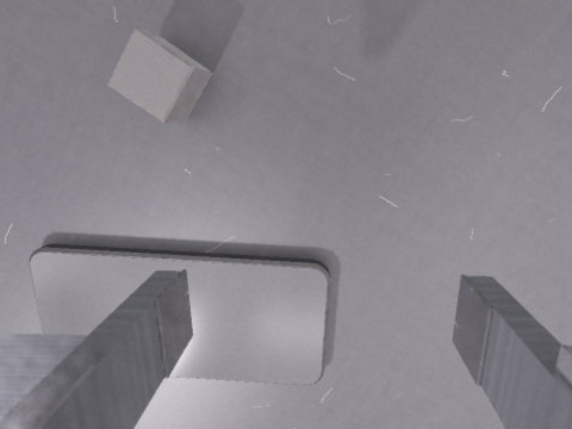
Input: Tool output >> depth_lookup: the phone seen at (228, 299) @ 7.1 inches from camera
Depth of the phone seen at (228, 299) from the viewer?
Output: 7.1 inches.
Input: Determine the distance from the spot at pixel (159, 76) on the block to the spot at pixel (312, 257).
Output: 4.1 inches.
